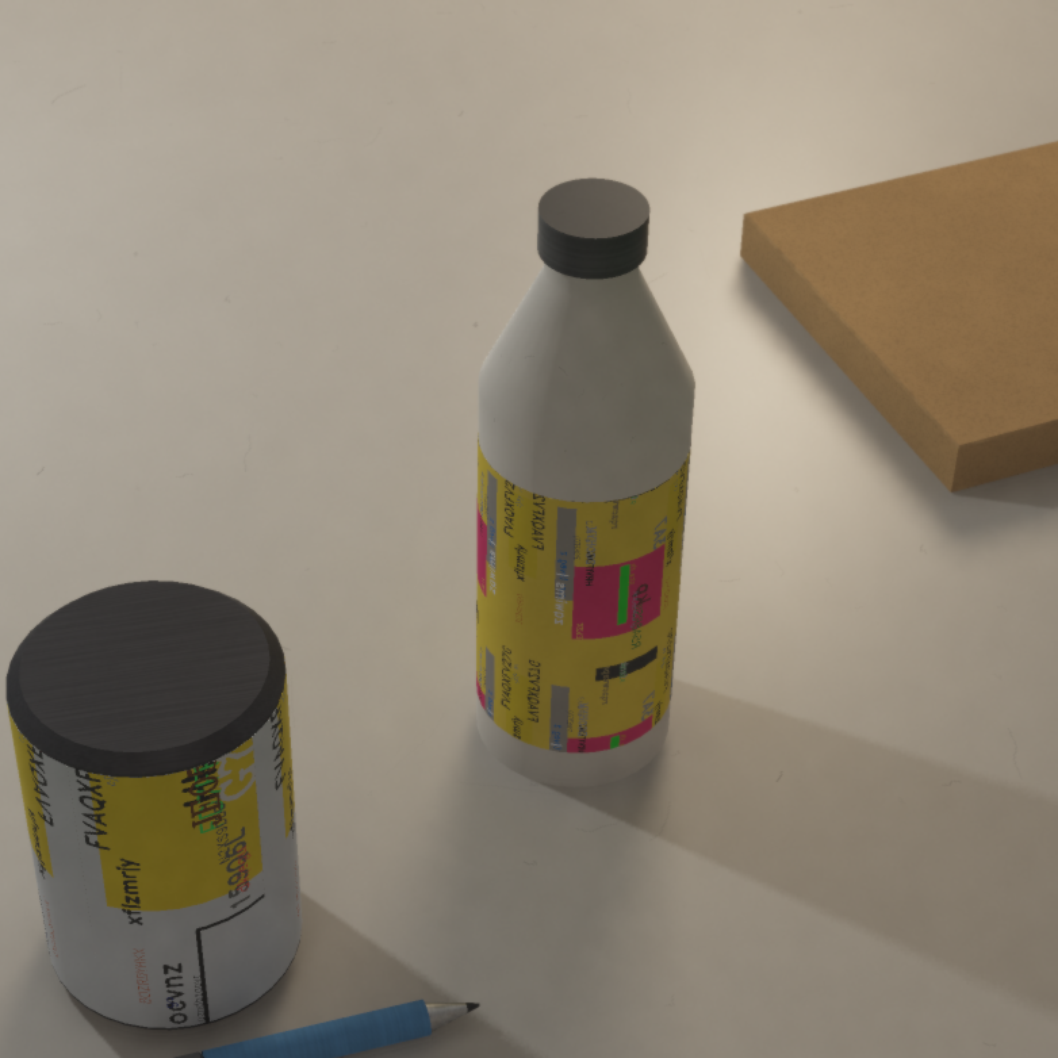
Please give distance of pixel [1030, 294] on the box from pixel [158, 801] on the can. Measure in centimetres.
45 cm

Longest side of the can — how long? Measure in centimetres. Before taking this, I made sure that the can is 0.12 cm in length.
That 0.12 cm doesn't fit this picture. I'd estimate 12.5 cm.

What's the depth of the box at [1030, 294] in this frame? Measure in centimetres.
91.1 cm

